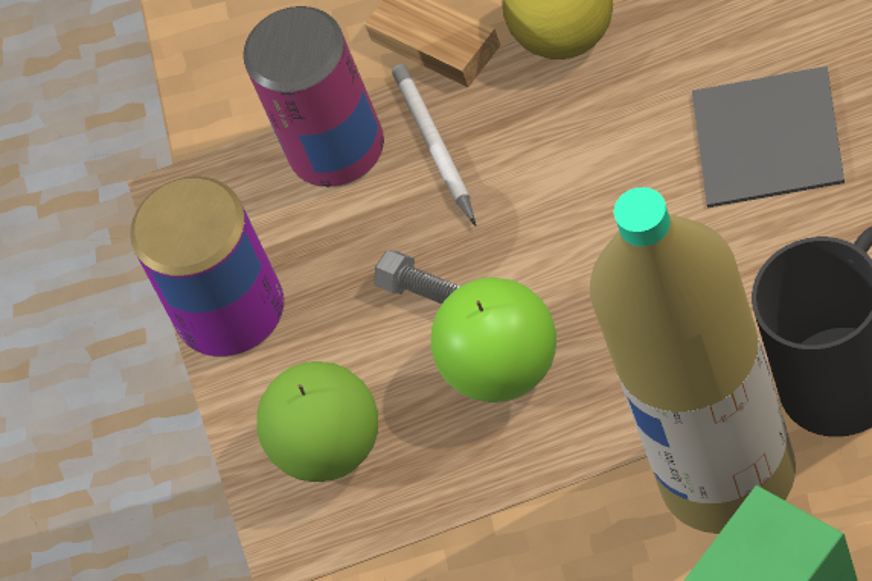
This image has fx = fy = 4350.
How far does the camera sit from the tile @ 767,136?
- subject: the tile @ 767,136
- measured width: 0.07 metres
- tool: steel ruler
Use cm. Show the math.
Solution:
Real span = 7.0 cm (given)
Opposite edges: (699, 149), (834, 124)
Span in pixels = √((834 − 699)² + (149 − 124)²) = 137 px
Distance = focal length × real span ÷ span in pixels = 4350 × 7.0 ÷ 137 = 222.3 cm
